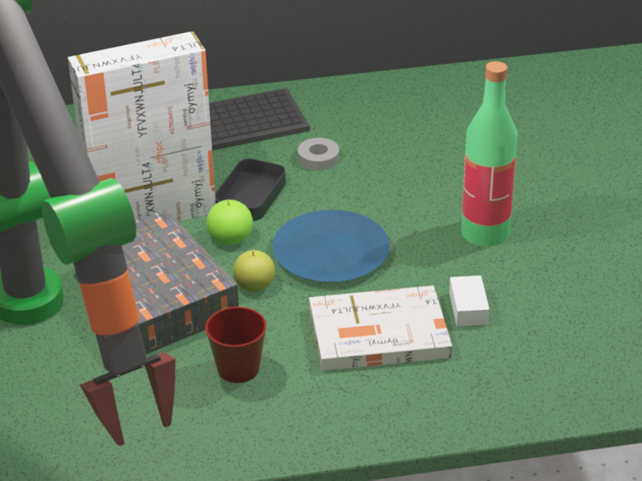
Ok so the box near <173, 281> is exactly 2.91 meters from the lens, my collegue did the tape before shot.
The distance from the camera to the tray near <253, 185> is 3.28 meters.
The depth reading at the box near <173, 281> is 2.91 meters.
